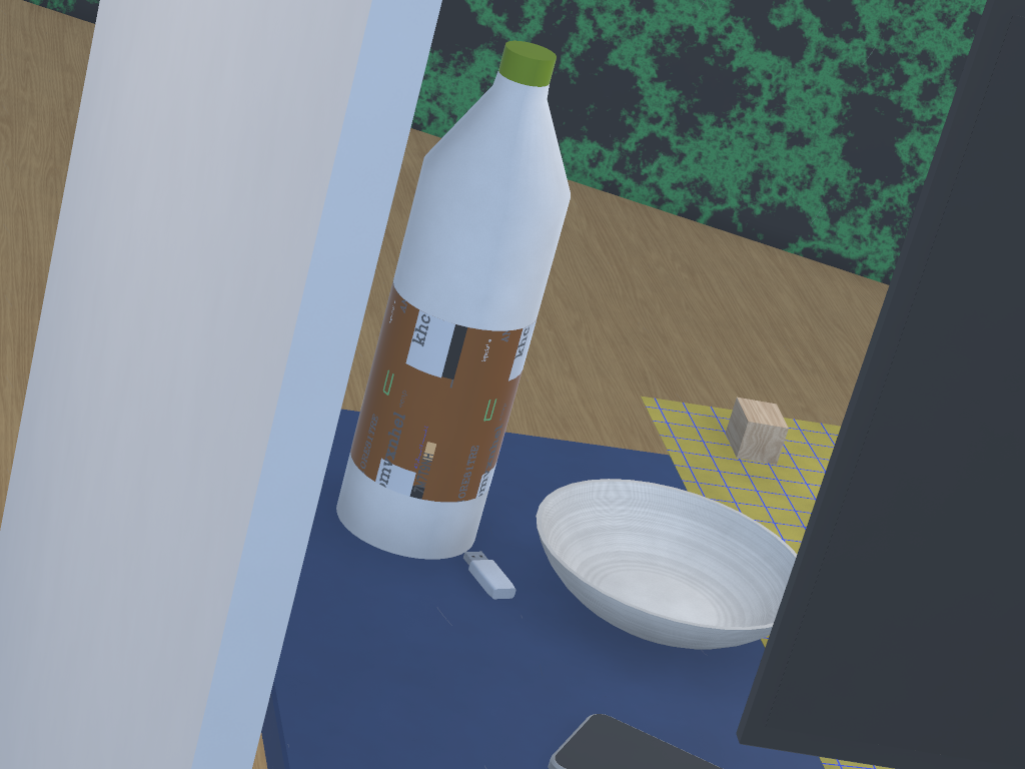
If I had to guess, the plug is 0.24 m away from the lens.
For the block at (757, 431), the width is 0.04 m.
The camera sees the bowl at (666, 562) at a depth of 1.54 m.
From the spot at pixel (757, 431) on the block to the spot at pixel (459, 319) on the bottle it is 0.37 m.
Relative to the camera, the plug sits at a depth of 1.47 m.
